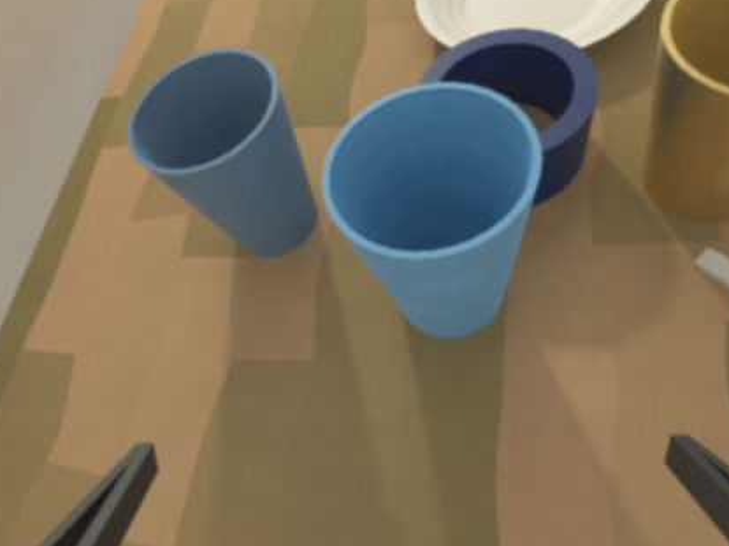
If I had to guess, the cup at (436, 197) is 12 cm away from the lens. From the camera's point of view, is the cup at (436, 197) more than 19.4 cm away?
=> Yes
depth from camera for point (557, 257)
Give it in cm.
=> 29.8
